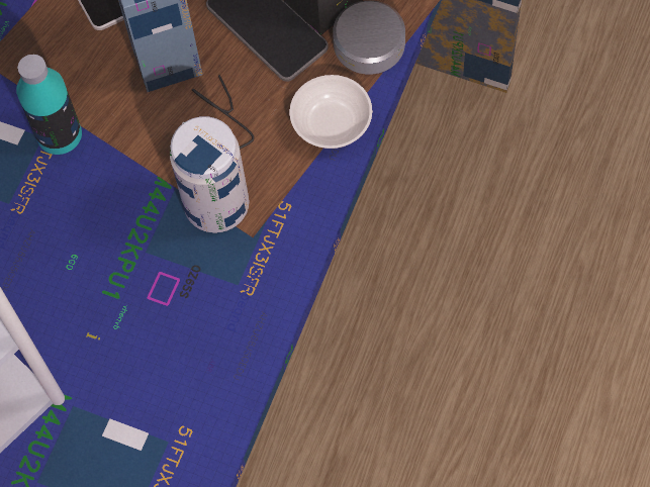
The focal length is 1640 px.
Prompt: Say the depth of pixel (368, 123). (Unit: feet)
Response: 6.2 feet

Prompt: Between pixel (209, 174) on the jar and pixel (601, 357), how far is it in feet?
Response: 4 feet

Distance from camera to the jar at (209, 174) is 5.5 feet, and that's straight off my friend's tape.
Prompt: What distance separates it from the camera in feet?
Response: 5.5 feet

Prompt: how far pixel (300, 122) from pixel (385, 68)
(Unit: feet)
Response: 0.4 feet

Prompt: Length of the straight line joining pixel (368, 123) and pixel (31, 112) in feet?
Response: 1.2 feet

